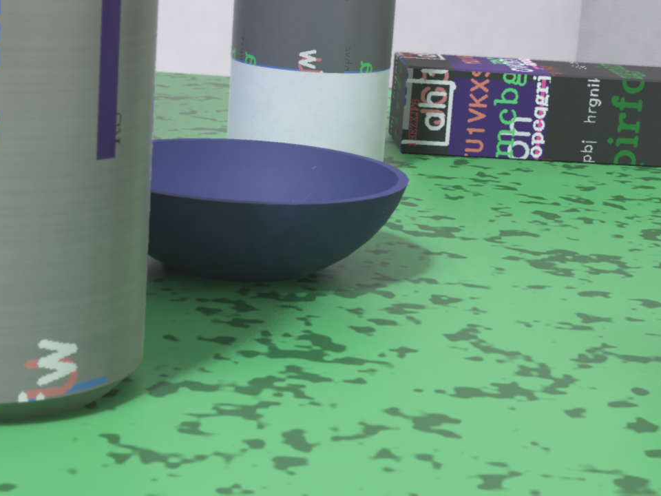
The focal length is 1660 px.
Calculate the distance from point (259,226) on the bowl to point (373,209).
3.4 cm

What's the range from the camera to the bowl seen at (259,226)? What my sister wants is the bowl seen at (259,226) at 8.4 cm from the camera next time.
43.4 cm

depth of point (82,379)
34.3 cm

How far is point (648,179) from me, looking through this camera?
65.5 cm

